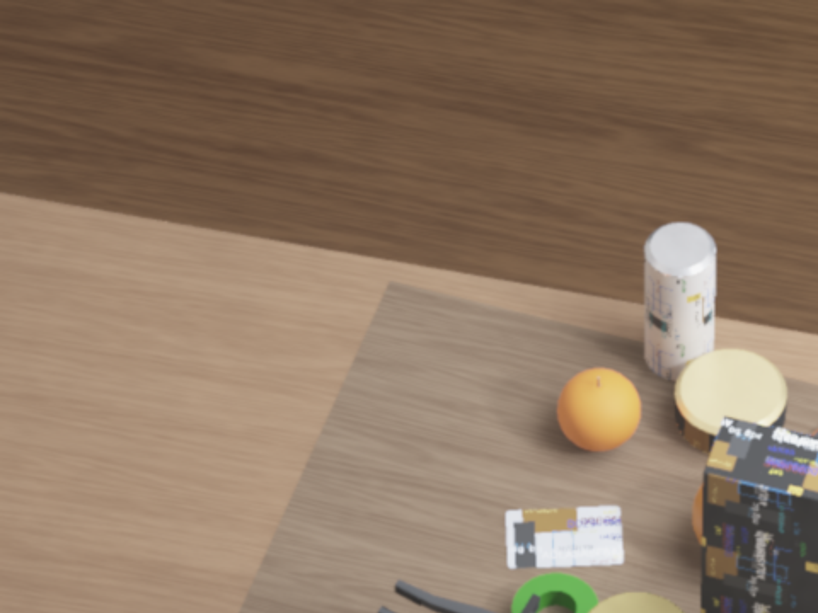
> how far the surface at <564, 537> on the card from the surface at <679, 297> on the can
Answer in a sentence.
It's about 20 centimeters.
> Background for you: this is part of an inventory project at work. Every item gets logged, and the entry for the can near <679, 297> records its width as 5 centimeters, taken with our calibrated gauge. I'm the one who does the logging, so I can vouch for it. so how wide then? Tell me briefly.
From what you told me, 5 centimeters.
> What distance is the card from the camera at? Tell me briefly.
335 centimeters.
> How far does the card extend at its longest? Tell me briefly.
8 centimeters end to end.
